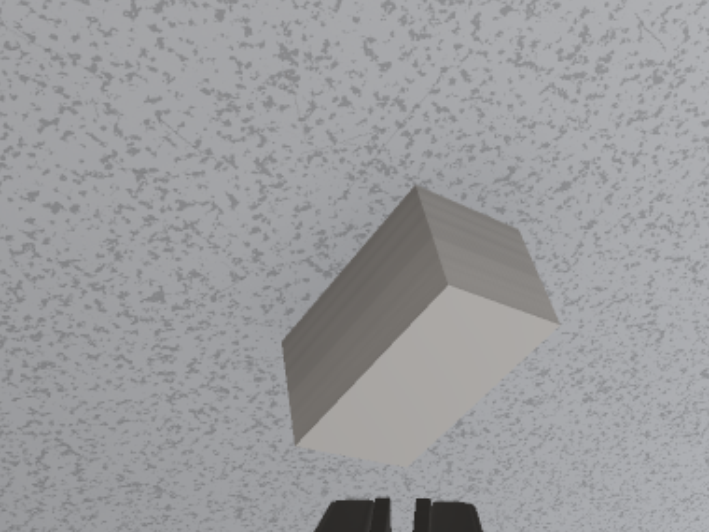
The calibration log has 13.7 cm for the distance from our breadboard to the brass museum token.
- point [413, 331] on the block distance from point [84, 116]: 9.3 cm
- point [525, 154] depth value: 22.6 cm
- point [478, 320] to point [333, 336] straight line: 4.7 cm
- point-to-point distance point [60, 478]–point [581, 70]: 21.7 cm
